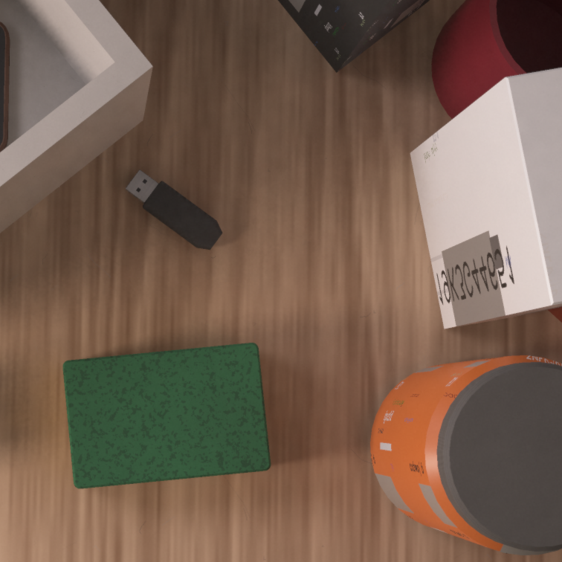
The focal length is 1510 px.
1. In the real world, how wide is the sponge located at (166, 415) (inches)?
about 2.4 inches
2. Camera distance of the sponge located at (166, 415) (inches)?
about 27.8 inches
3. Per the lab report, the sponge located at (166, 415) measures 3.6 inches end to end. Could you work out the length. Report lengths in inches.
3.6 inches
